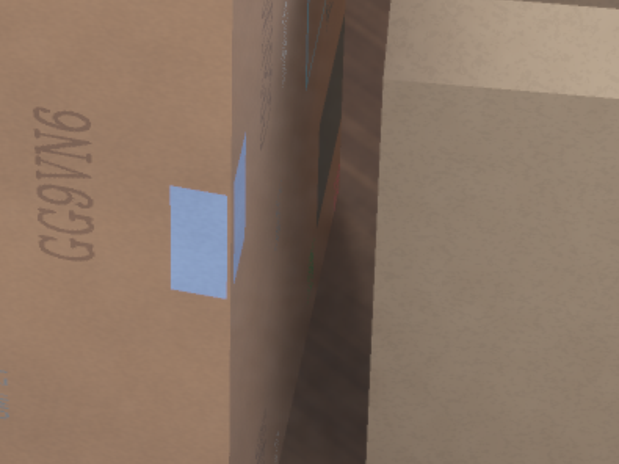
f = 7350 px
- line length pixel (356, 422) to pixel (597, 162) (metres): 0.11
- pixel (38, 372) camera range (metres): 0.844
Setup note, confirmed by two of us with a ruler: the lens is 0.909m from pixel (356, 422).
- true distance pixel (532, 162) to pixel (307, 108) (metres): 0.051
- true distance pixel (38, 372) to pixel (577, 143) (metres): 0.067
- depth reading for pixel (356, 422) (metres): 0.909
